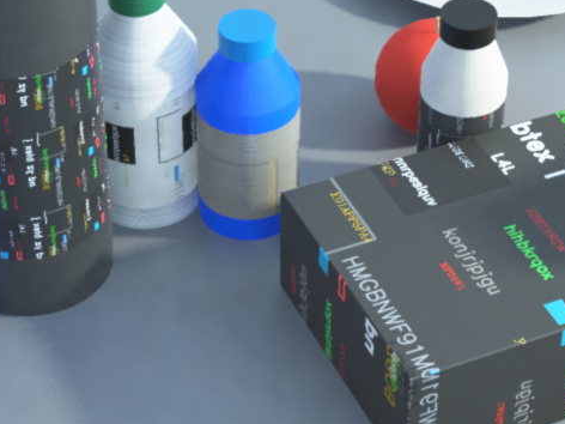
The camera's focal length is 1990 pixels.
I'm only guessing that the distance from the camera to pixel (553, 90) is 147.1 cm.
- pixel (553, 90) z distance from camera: 119.1 cm
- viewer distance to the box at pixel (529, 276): 97.1 cm
